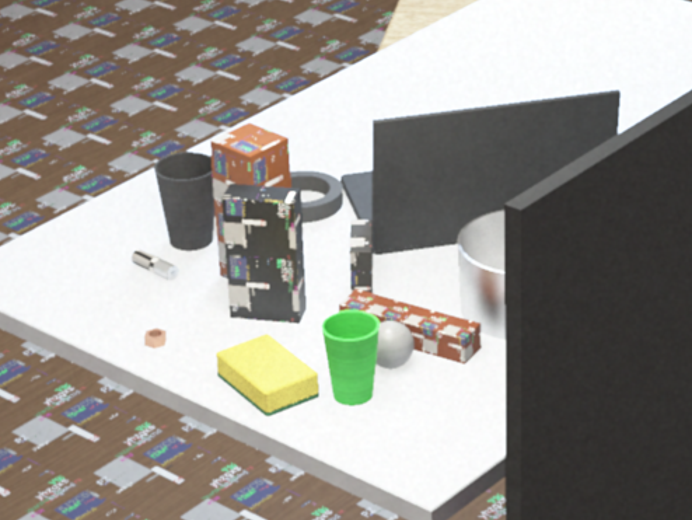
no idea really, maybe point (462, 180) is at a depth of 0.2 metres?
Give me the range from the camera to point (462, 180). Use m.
approximately 2.9 metres
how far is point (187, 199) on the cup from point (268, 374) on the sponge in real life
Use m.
approximately 0.4 metres
